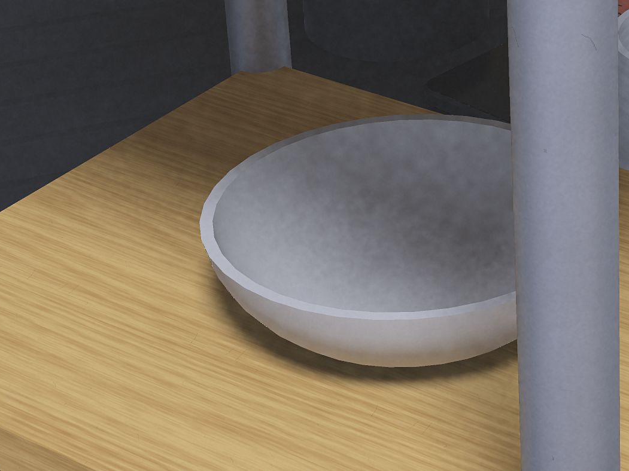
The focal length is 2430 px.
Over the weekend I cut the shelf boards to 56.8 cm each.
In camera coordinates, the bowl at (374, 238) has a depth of 59.5 cm.
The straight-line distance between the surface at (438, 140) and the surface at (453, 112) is 46.3 cm.
